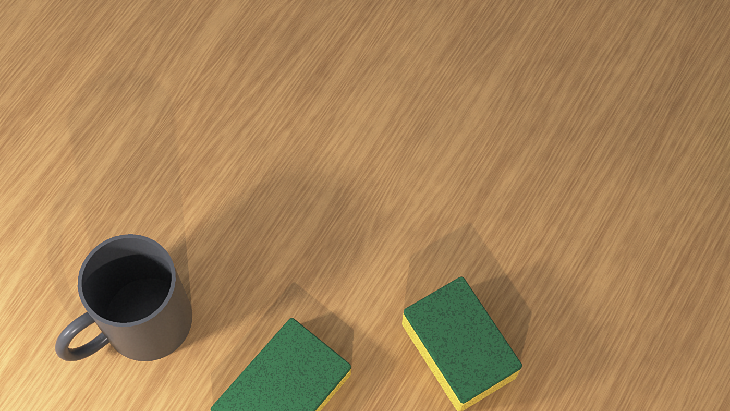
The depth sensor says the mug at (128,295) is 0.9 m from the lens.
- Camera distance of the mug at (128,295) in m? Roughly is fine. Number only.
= 0.9
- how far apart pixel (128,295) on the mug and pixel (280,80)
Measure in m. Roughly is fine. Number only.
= 0.22
